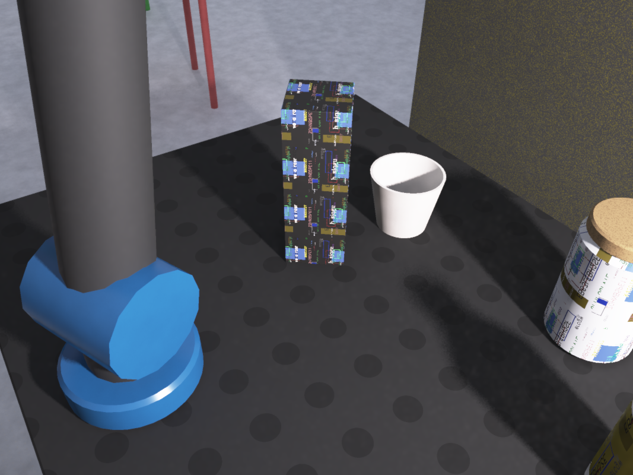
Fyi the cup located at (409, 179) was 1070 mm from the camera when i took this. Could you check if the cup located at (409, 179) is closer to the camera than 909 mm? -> No
